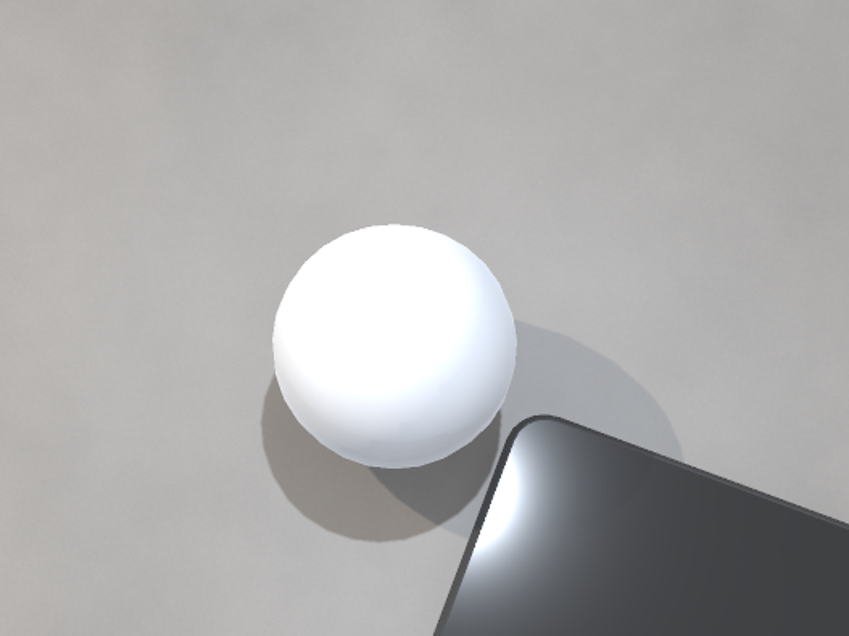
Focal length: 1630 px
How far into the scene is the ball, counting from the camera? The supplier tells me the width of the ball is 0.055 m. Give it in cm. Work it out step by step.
Physical size ≈ 5.5 cm (as stated)
Edges: (309, 431), (481, 259)
Size in pixels = √((481 - 309)² + (431 - 259)²) = 243 px
Depth = focal length · physical size / size in pixels = 1630 · 5.5 / 243 = 36.9 cm
